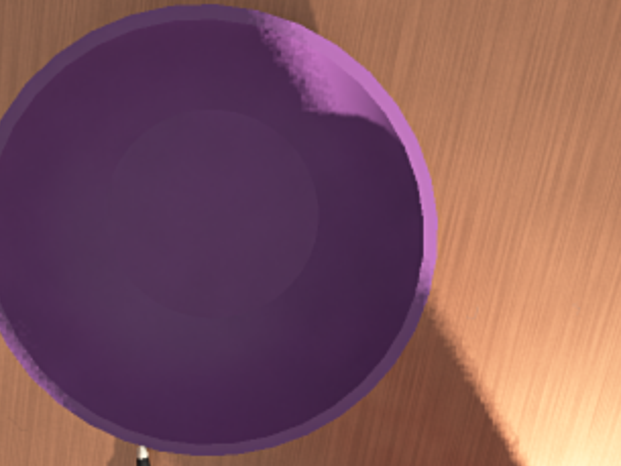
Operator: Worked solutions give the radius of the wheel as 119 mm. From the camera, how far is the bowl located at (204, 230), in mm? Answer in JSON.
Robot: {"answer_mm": 214}
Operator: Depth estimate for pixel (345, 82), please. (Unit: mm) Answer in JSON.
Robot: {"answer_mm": 186}
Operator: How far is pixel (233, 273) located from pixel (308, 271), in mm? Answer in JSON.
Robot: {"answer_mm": 20}
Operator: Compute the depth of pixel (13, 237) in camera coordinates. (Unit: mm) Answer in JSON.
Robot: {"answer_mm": 191}
